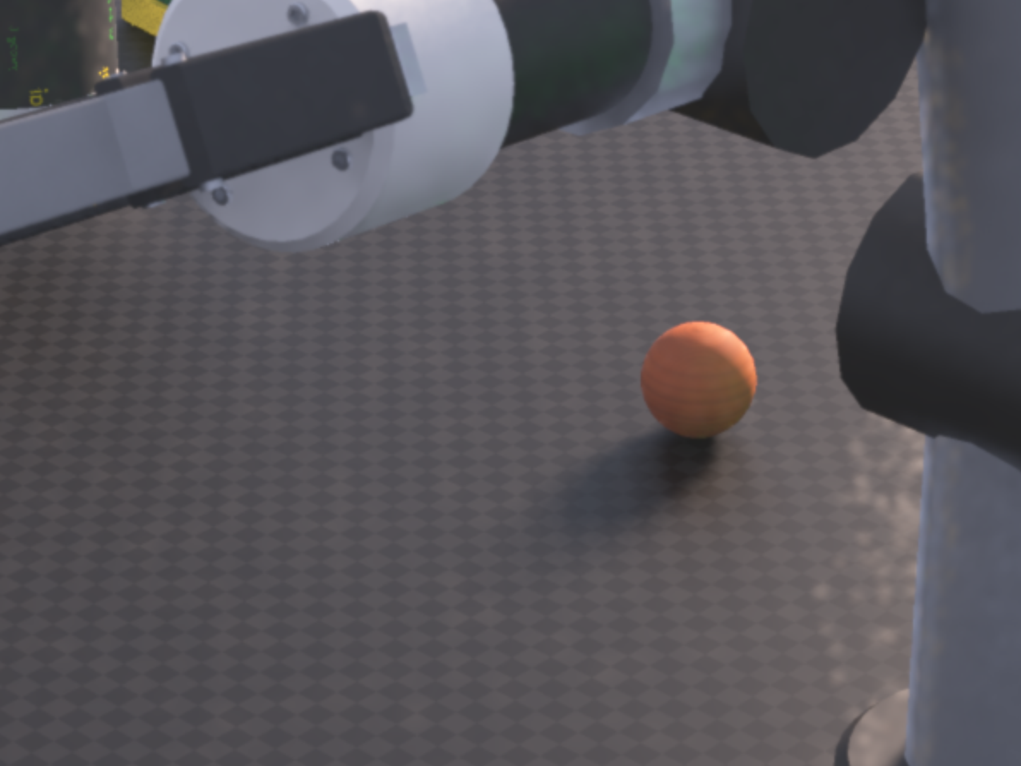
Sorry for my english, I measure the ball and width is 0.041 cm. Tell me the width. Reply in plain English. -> Roughly 0.041 m. The 0.041 cm figure must have the wrong number or unit.
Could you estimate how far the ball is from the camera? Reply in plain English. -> 1.172 m.
